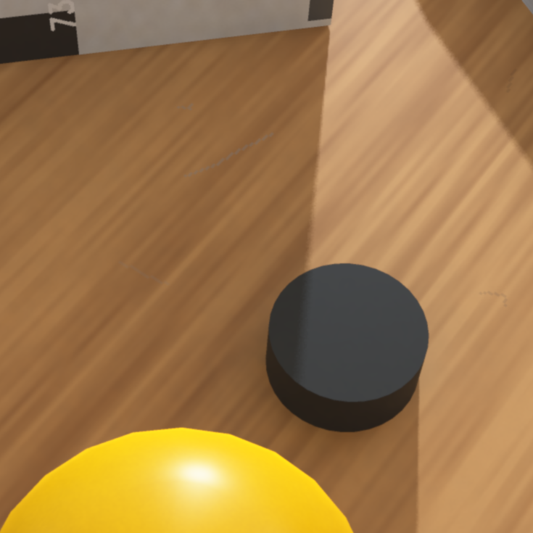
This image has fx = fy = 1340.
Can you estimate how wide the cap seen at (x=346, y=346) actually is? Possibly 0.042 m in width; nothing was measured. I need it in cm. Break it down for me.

Distance ≈ 31.1 cm
Edges: (269, 325), (421, 369)
Apparent size = √((421 - 269)² + (369 - 325)²) = 158 px
True size = distance × apparent size / focal length = 31.1 × 158 / 1340 = 3.7 cm
